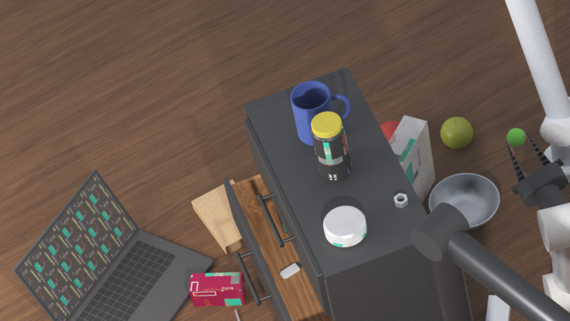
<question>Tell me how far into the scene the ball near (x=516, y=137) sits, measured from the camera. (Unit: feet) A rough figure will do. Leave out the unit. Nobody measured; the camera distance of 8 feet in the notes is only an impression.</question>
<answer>14</answer>
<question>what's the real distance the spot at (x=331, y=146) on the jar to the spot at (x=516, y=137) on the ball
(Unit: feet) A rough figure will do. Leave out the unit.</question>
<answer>2</answer>
